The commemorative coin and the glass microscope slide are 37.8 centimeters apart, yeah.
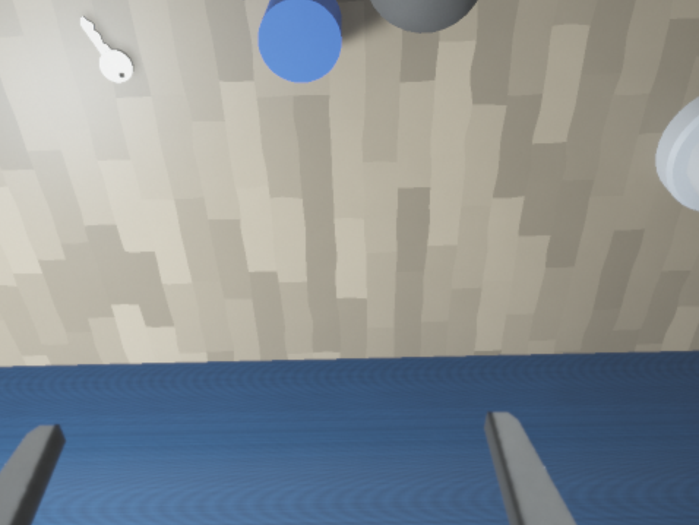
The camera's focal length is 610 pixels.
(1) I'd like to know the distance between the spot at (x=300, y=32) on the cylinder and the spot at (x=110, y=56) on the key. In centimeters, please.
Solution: My estimate is 13.2 centimeters.
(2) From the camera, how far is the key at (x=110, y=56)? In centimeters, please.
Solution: Around 38.3 centimeters.
